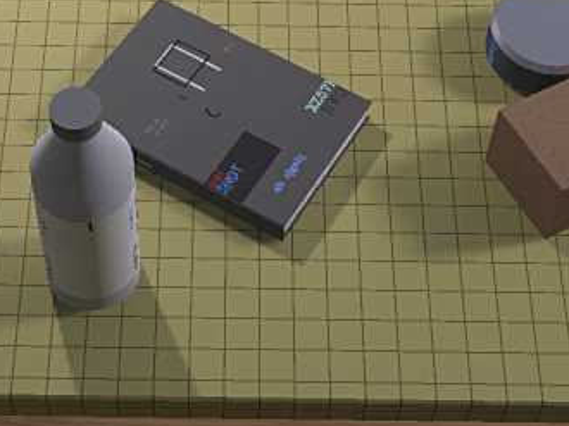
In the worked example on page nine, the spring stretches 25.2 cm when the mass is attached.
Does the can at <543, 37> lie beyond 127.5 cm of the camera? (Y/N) N
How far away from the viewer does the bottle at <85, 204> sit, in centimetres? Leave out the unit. 88.7
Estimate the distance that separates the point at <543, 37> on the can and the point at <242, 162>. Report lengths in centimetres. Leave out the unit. 23.9
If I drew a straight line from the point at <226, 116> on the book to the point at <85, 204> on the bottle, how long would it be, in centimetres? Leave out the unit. 20
